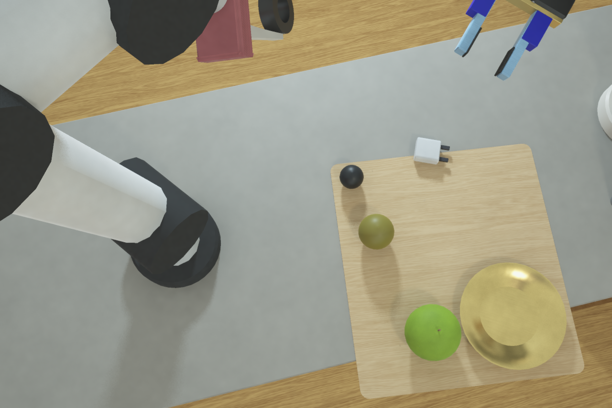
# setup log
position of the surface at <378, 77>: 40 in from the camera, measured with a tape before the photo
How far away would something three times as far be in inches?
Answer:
120
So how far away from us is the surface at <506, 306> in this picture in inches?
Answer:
35.1
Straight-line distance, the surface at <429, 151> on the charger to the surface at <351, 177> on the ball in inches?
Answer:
5.7
